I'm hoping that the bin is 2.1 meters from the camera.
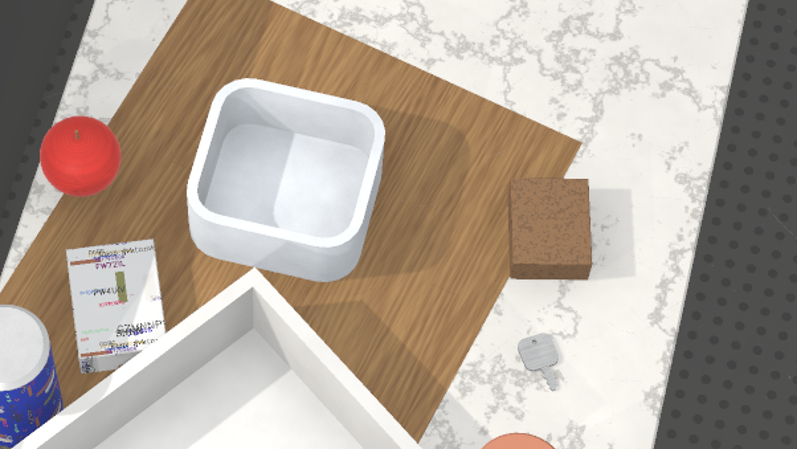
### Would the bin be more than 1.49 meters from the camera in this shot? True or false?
true

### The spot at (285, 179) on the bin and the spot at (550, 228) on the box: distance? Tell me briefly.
About 0.21 meters, straight-line.

